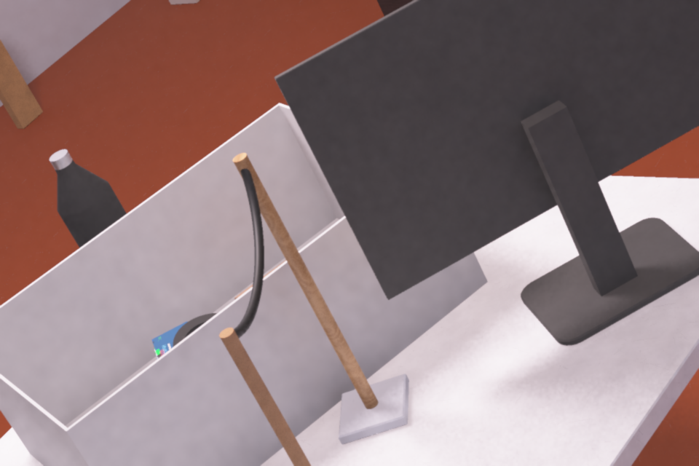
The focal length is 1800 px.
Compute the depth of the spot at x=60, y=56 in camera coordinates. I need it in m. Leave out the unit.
5.77
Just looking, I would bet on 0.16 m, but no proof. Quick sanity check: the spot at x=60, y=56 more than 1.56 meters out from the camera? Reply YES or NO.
YES
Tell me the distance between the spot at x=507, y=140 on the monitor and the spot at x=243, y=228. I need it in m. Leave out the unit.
0.62
